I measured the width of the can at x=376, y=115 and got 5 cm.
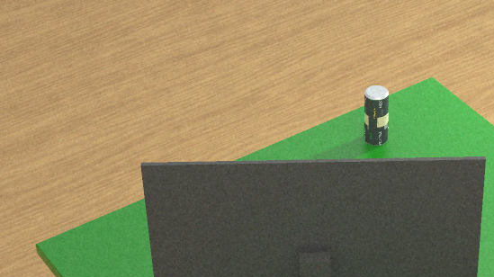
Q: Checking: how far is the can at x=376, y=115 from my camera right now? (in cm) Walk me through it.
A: Actual span ≈ 5.0 cm (given)
Edges: (364, 115), (388, 115)
Apparent span = 388 - 364 = 24 px
Focal length ≈ 1520 px
Depth = focal length * actual span / apparent span = 1520 * 5.0 / 24 = 316.7 cm
